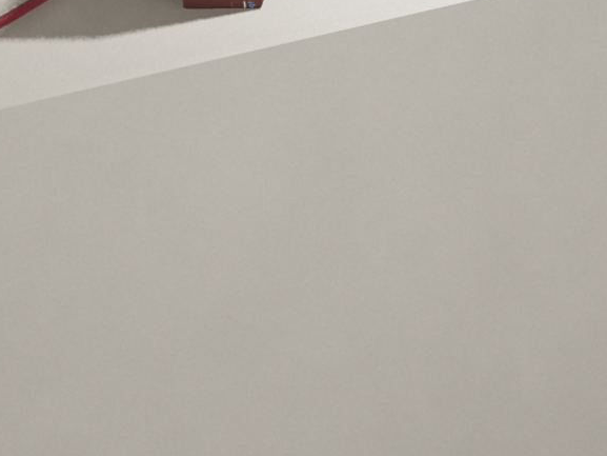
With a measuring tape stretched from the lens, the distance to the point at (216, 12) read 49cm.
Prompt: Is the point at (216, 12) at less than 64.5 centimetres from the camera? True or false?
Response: True.

